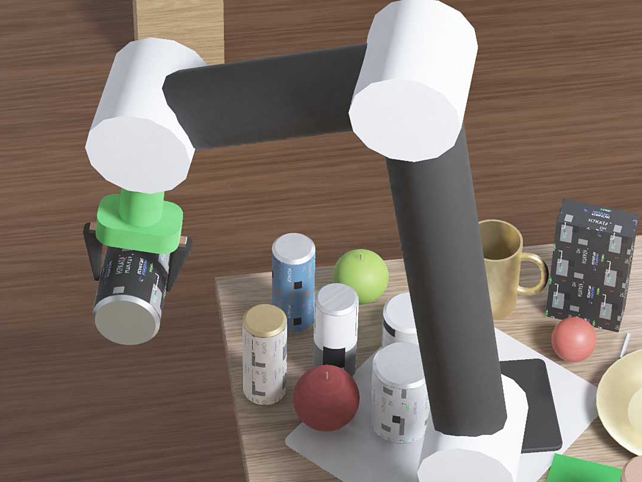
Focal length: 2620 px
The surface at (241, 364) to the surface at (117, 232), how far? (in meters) approx 0.51 m
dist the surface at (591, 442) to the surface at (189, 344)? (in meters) approx 1.06 m
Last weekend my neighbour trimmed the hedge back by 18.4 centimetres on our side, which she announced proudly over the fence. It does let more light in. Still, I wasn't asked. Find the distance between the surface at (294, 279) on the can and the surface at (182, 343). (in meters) ~0.9 m
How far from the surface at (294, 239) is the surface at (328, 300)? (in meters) About 0.11 m.
